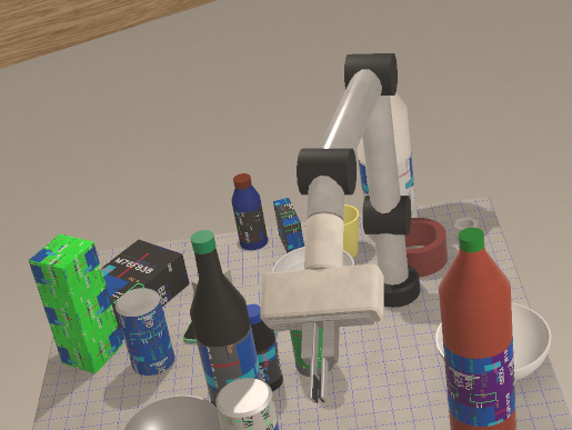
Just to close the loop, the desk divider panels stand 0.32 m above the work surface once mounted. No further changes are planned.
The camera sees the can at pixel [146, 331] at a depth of 1.61 m.
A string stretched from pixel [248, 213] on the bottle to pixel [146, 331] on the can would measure 0.34 m.
